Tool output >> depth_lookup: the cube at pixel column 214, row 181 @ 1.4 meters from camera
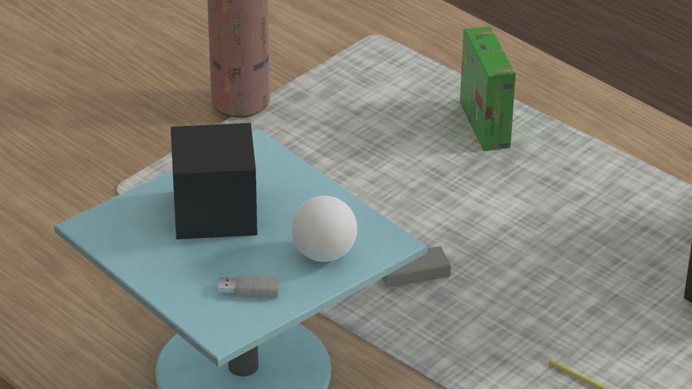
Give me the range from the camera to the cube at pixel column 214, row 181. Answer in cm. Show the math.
Distance = 140.0 cm, as given
There's nothing to calculate: the depth is 140.0 cm.
